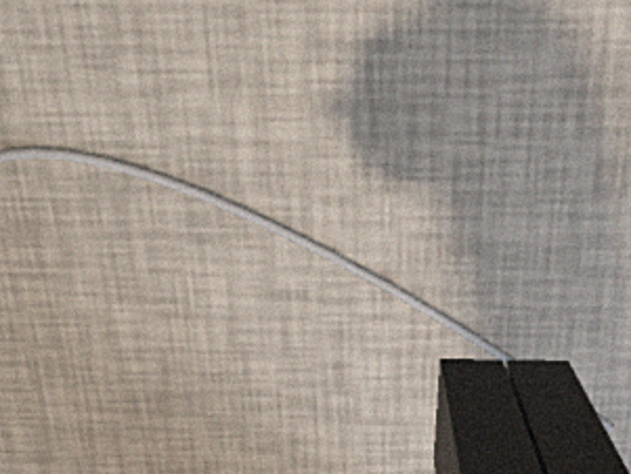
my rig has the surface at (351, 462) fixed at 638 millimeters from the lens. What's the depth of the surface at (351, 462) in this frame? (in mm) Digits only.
638

